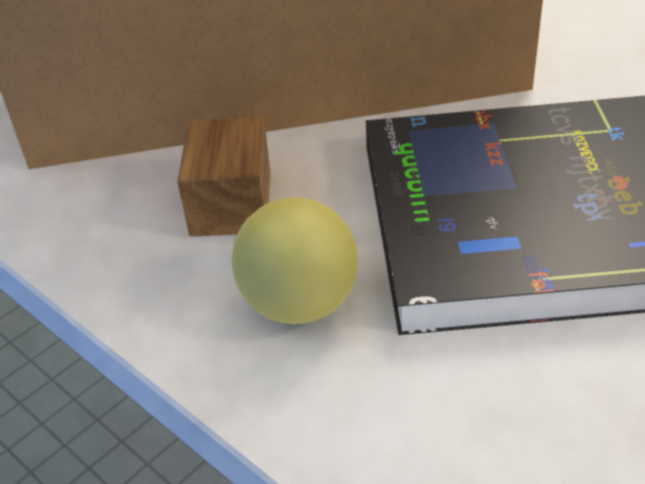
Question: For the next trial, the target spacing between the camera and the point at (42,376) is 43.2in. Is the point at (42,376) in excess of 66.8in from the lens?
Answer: No.

